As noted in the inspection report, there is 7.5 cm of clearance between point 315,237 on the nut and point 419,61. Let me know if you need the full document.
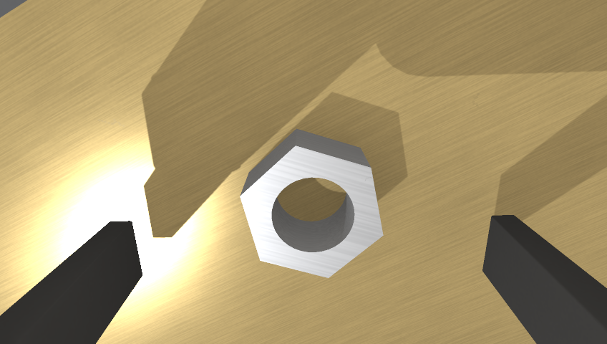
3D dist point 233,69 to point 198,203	5.6 cm.
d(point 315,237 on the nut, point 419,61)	7.5 cm.
